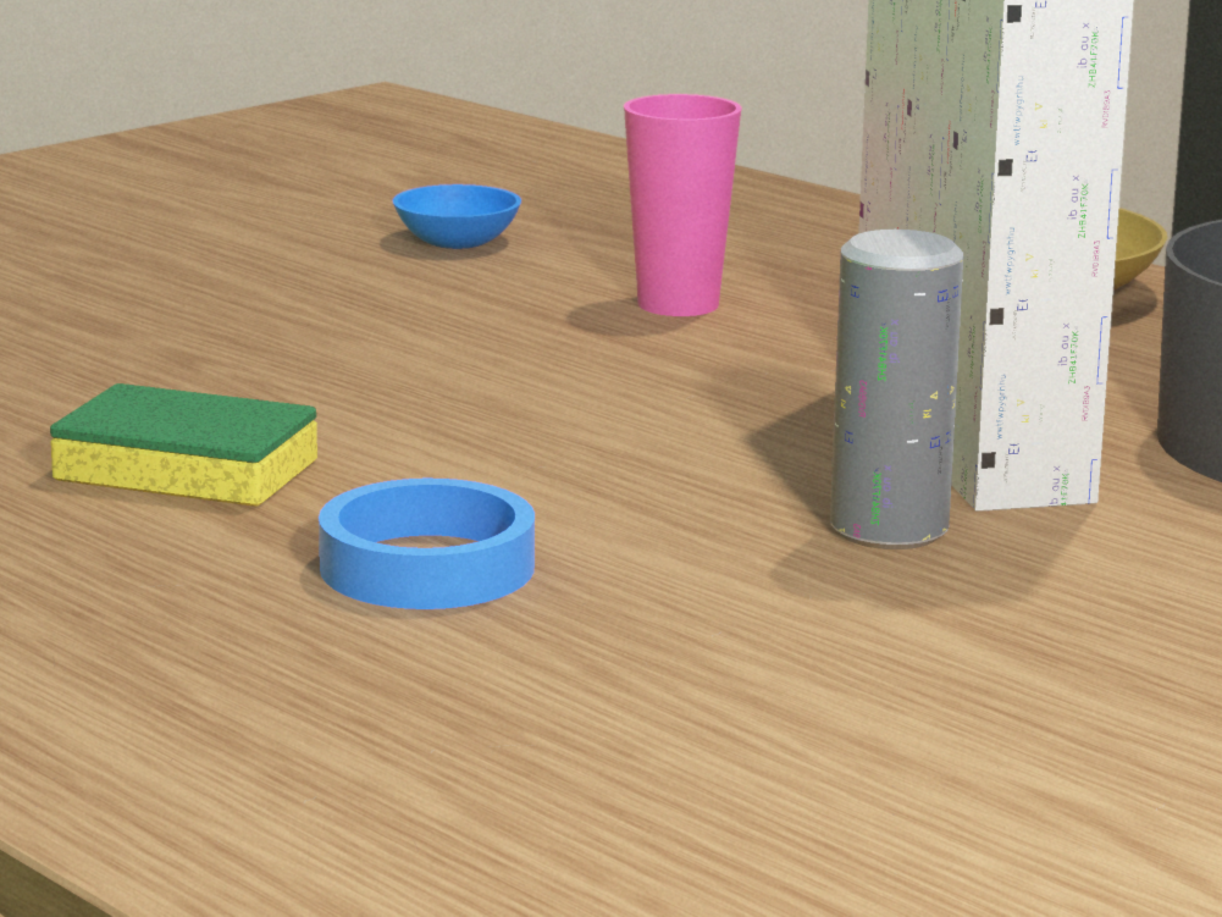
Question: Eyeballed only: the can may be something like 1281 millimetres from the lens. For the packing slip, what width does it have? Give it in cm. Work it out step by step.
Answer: Distance from the camera ≈ 123.2 cm
Endpoints: (835, 387), (954, 391)
Size in the image = sqrt((954 - 835)^2 + (391 - 387)^2) = 119 px
Focal length ≈ 2830 px
Real size = distance from the camera * size in the image / focal length = 123.2 * 119 / 2830 = 5.2 cm
